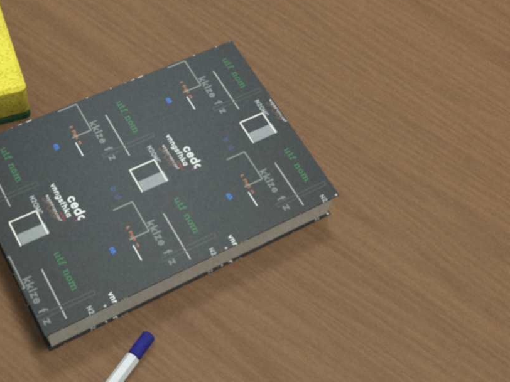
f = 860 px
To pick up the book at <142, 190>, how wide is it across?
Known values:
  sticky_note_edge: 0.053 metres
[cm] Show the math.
Distance from the camera ≈ 48.3 cm
Endpoints: (104, 90), (197, 279)
Apparent size = √((197 − 104)² + (279 − 90)²) = 211 px
Real size = distance from the camera × apparent size ÷ focal length = 48.3 × 211 ÷ 860 = 11.9 cm
